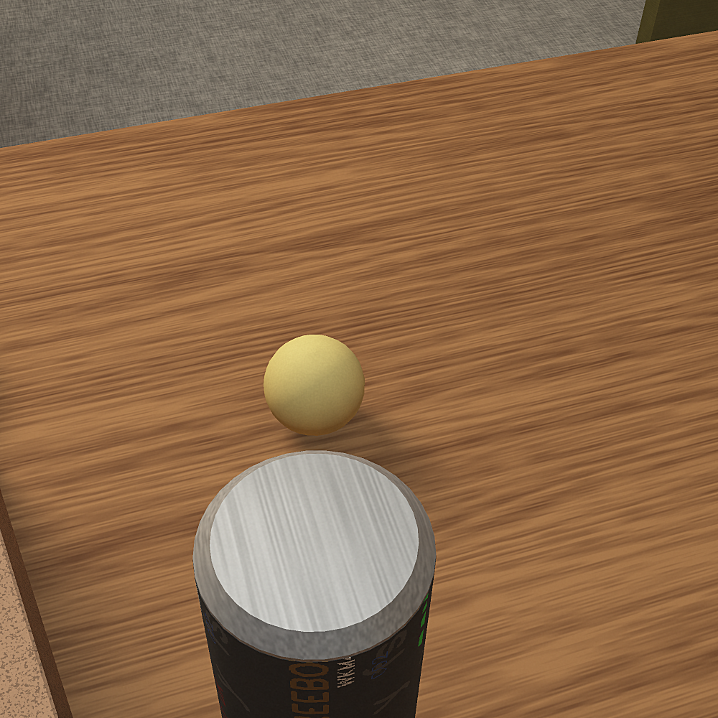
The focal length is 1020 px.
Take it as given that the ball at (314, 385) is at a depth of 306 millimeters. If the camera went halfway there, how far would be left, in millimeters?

That would be 153 millimeters.

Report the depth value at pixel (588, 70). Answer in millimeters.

That's 480 millimeters.

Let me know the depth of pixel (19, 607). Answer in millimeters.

The camera is 224 millimeters from pixel (19, 607).

